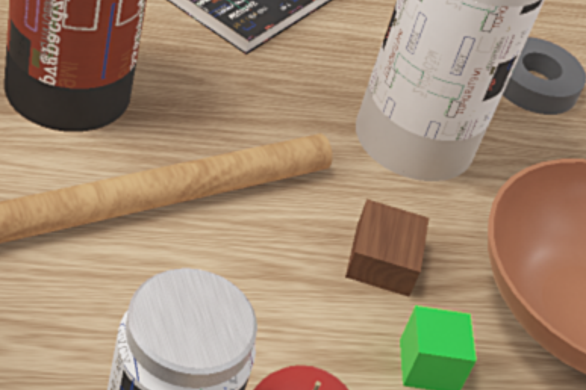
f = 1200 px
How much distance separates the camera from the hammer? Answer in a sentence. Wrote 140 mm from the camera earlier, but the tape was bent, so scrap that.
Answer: The distance from the camera to the hammer is 722 mm.
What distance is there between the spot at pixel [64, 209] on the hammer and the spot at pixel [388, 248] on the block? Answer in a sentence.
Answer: Measured in 3D, the distance from the spot at pixel [64, 209] on the hammer to the spot at pixel [388, 248] on the block is 201 mm.
